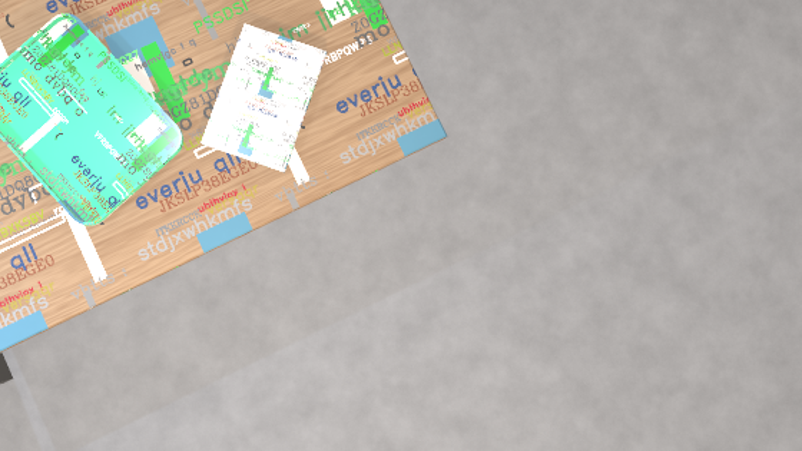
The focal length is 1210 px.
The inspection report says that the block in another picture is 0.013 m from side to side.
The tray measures 0.26 m across.
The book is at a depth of 1.66 m.
